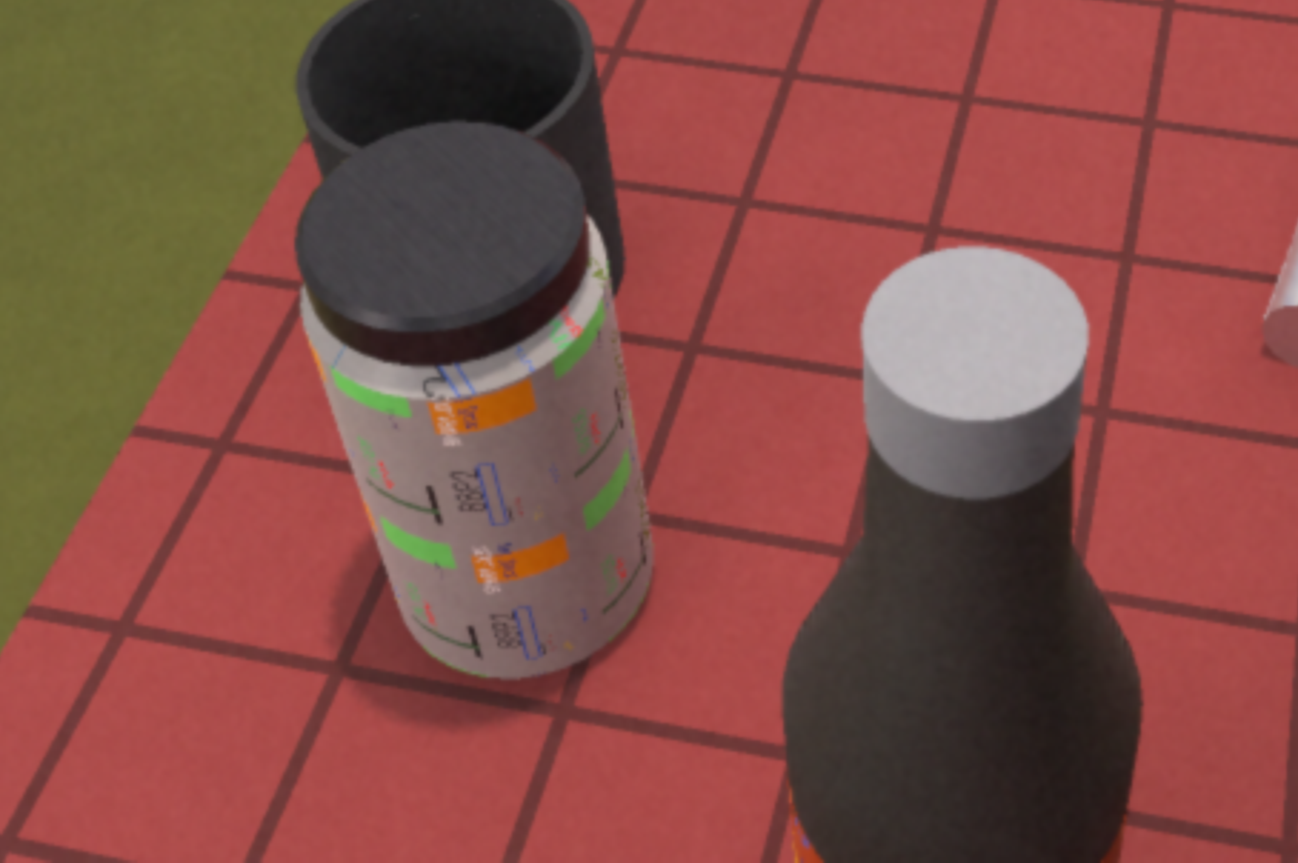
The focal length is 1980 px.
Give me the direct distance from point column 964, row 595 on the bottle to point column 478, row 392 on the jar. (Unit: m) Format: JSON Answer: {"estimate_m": 0.155}
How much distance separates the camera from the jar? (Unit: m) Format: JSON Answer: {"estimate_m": 0.403}
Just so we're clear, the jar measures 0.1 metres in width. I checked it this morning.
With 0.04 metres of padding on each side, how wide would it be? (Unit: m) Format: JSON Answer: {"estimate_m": 0.18}
